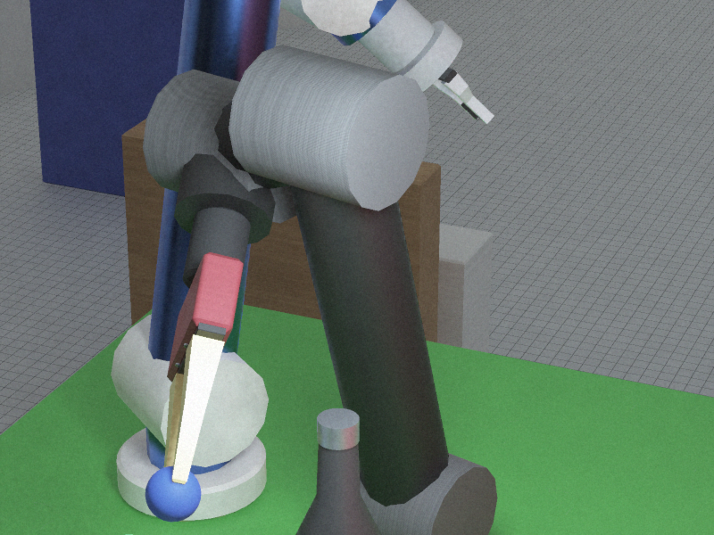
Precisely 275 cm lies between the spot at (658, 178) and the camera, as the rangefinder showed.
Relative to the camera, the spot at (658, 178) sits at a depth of 275 cm.
